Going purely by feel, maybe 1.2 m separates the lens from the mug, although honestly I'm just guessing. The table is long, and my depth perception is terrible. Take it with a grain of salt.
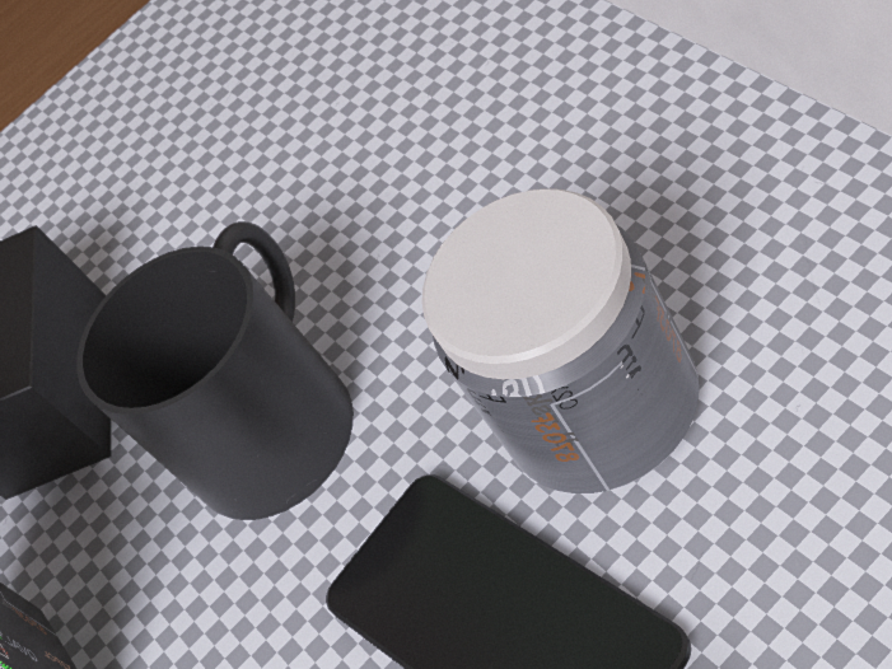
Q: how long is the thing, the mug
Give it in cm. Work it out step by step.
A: Distance ≈ 65.7 cm
Endpoints: (153, 258), (273, 514)
Span in pixels = sqrt((273 - 153)^2 + (514 - 258)^2) = 283 px
Focal length ≈ 1470 px
Physical span = distance * span in pixels / focal length = 65.7 * 283 / 1470 = 12.6 cm
